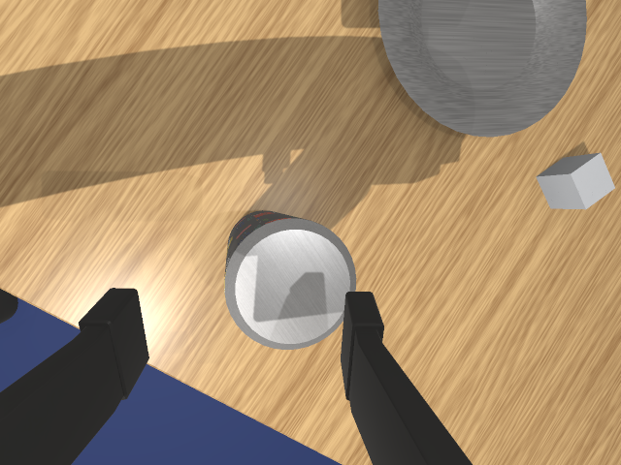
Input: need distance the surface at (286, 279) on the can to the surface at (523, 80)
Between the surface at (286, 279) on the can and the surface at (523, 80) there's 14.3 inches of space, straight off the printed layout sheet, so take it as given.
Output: 14.3 inches
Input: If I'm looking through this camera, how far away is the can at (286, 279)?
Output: 6.9 inches
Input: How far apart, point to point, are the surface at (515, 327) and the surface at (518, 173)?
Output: 7 inches
